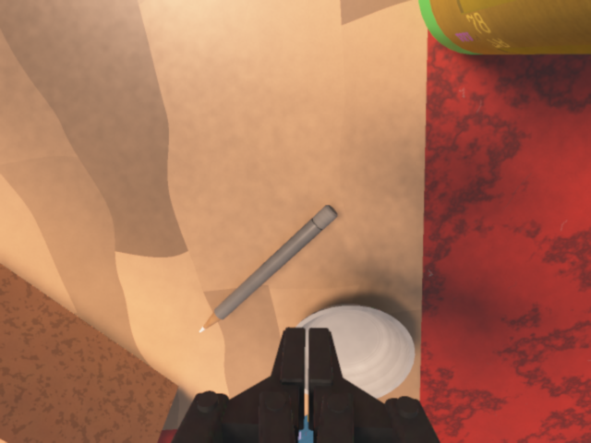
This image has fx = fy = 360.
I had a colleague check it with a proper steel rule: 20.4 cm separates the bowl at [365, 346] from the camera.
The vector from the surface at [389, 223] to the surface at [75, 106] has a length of 15.2 cm.
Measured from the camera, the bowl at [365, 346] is 20.4 cm away.
